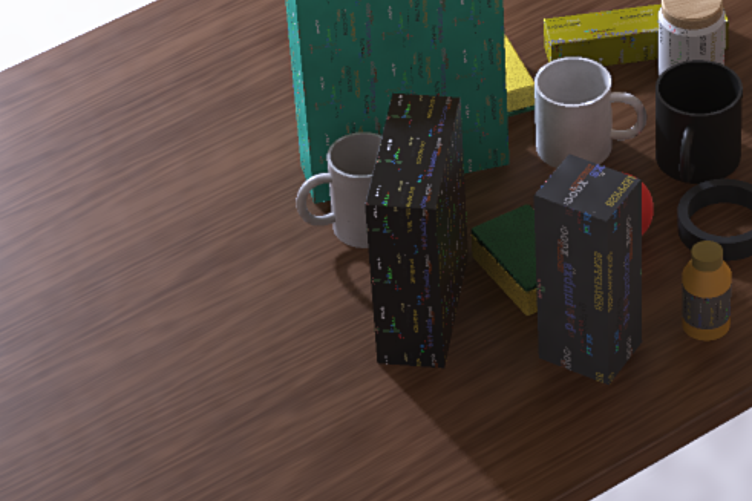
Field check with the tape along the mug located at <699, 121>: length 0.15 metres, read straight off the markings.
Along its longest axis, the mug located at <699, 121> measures 0.15 metres.
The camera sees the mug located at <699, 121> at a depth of 4 metres.
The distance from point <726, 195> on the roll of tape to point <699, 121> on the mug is 0.1 metres.
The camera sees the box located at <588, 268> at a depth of 3.71 metres.
